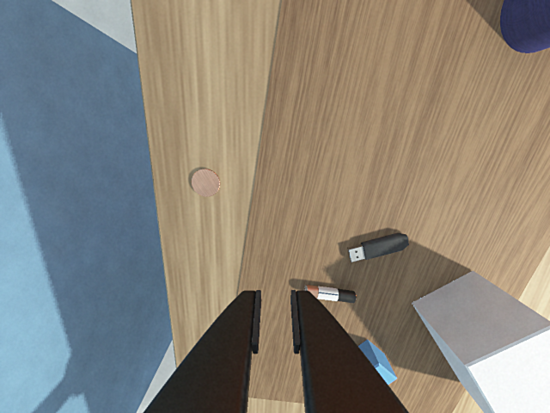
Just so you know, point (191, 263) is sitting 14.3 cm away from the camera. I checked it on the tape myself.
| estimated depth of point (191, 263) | 14.3 cm |
